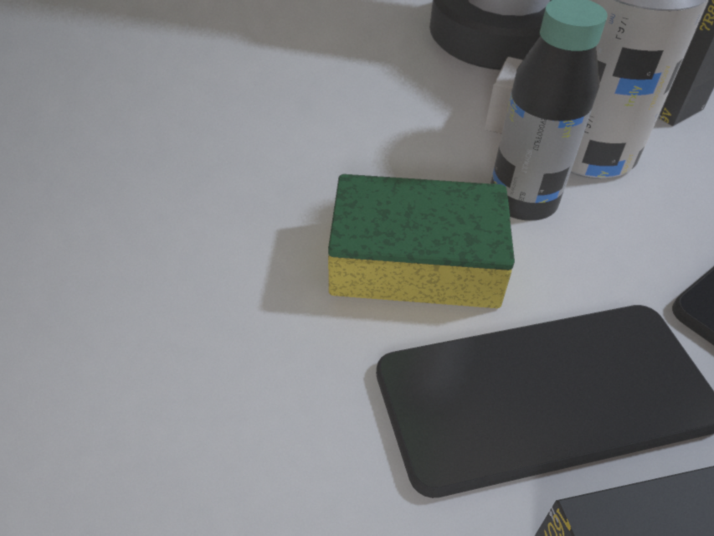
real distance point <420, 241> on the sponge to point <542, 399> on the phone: 97 mm.
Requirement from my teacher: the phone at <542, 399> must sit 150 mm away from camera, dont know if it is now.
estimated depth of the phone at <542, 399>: 319 mm.
